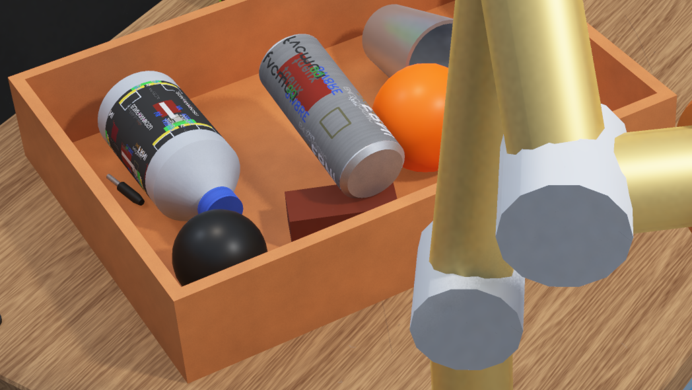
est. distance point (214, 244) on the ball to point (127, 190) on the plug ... 161 mm
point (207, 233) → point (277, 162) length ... 173 mm
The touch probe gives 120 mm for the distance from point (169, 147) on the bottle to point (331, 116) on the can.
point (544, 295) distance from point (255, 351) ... 205 mm
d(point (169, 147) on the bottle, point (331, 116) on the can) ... 120 mm
